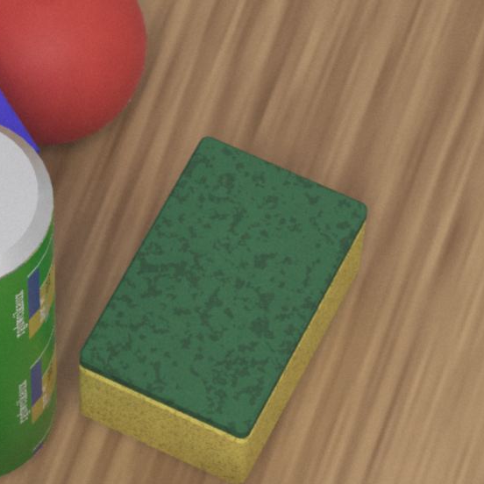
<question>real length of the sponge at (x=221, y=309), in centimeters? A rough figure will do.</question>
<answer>around 9 centimetres</answer>
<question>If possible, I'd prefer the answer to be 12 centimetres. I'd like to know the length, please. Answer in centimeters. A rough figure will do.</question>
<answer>around 9 centimetres</answer>
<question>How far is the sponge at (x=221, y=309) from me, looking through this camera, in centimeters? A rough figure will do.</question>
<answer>around 103 centimetres</answer>
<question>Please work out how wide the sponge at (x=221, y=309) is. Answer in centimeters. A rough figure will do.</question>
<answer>around 6 centimetres</answer>
